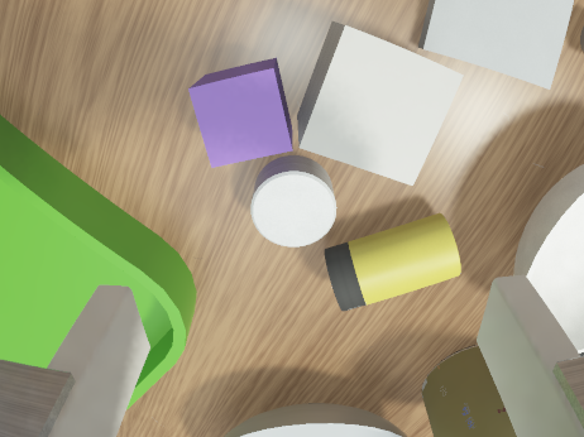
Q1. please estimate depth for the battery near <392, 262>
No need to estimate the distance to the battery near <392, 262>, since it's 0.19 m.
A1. 0.19 m

